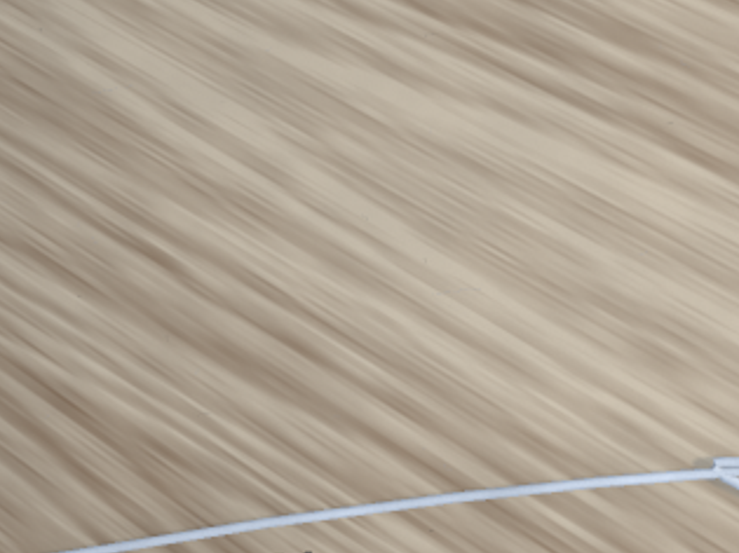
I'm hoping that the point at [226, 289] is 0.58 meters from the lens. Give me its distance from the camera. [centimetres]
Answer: 29.6
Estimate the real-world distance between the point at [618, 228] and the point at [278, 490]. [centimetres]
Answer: 16.5
